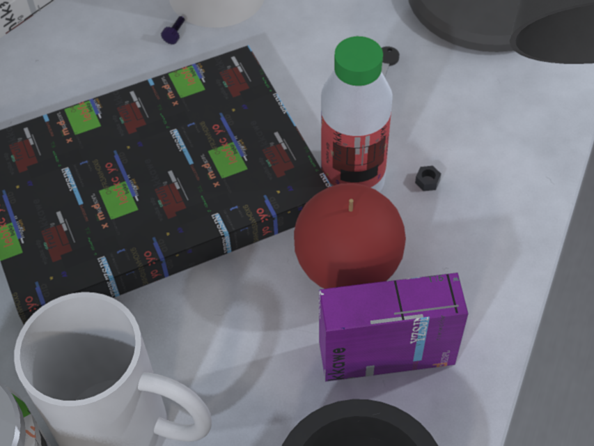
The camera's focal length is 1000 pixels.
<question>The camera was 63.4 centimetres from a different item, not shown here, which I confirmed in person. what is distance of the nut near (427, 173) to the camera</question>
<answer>72 centimetres</answer>
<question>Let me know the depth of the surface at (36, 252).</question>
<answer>66.6 centimetres</answer>
